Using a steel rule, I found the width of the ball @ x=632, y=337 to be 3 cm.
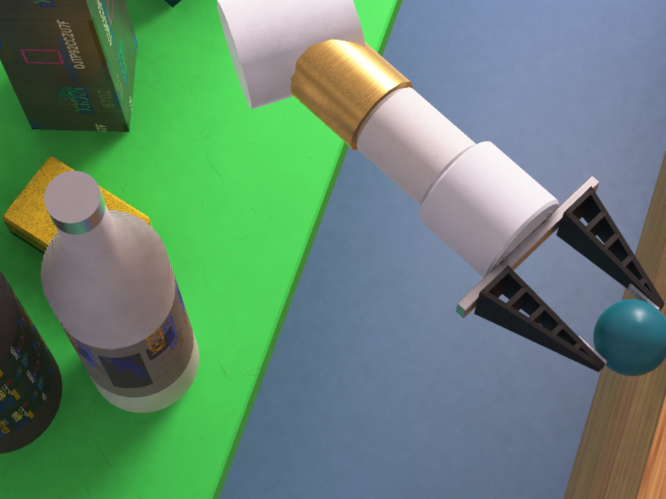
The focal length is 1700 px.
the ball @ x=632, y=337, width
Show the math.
True size: about 3.0 cm, as given
There's nothing to calculate: the width is 3.0 cm.
